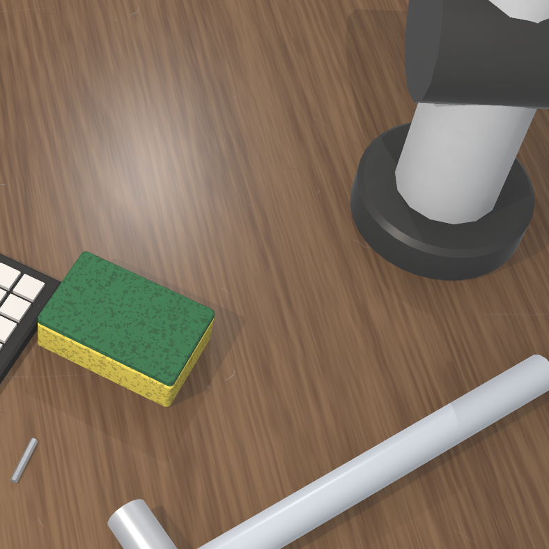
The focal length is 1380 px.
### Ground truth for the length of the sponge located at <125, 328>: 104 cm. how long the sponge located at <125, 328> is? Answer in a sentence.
104 cm can't be right. It looks like about 104 mm.

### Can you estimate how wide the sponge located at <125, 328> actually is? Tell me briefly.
Around 72 mm across.

